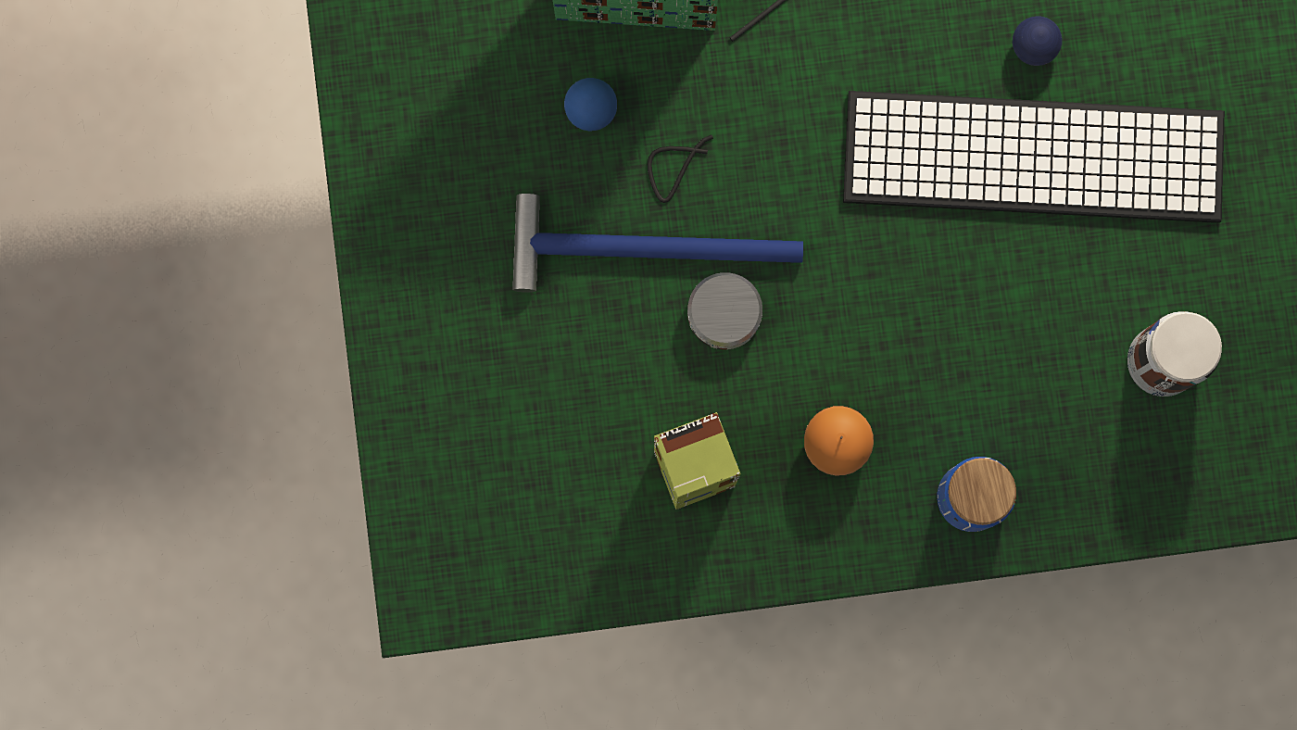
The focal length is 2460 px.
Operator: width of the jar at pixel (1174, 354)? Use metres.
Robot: It measures about 0.08 m.
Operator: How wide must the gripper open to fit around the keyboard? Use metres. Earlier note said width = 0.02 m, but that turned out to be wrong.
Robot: 0.13 m or so.
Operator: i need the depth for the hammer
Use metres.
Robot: Estimated at 2.81 m.
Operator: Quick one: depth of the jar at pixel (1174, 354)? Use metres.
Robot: About 2.68 m from the camera.
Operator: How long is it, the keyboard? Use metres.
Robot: Estimated 0.43 m.
